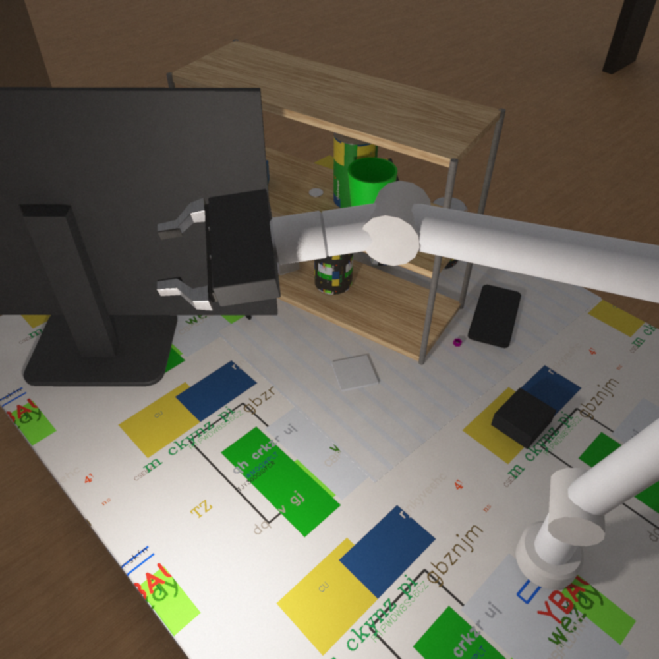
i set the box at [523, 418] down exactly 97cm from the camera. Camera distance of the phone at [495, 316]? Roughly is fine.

116cm

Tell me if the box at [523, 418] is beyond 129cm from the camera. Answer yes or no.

No

